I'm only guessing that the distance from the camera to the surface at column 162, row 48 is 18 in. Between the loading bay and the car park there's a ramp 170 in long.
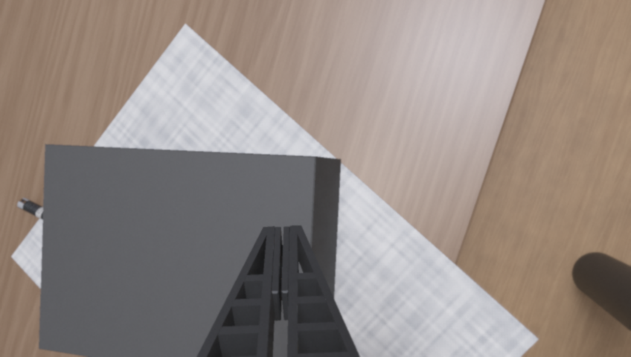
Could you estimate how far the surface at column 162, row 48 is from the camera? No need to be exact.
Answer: About 17 in.
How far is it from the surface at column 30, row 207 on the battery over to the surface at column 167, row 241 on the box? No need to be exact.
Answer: About 8 in.
